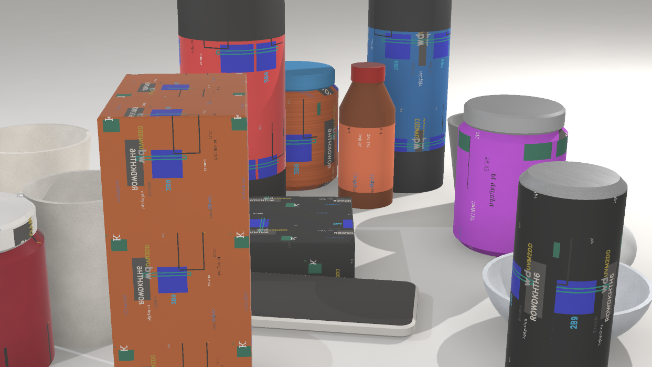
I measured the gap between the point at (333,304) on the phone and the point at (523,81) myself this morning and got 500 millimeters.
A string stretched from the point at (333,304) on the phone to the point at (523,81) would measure 500 millimeters.
